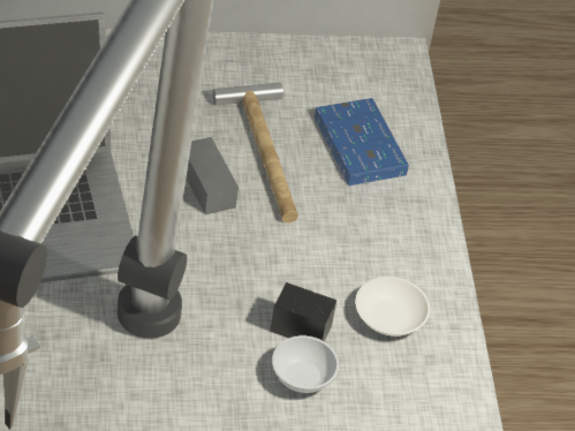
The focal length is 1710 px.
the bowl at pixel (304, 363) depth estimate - 7.8 ft.
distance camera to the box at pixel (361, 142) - 8.8 ft.
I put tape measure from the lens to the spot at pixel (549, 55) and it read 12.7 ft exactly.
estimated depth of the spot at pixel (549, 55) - 12.7 ft.
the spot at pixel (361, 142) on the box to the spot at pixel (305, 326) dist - 1.3 ft.
